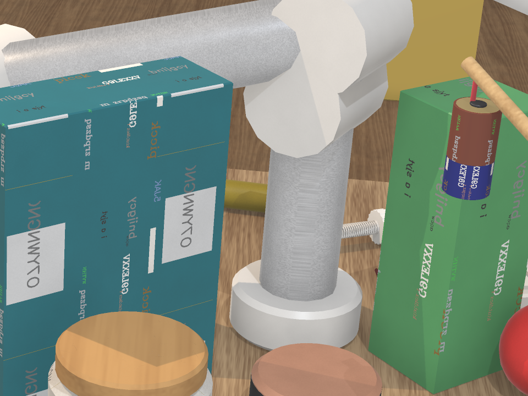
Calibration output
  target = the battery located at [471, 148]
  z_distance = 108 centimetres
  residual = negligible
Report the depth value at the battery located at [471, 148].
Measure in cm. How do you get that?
Distance = 108.0 cm, as given
Answer: 108.0 cm
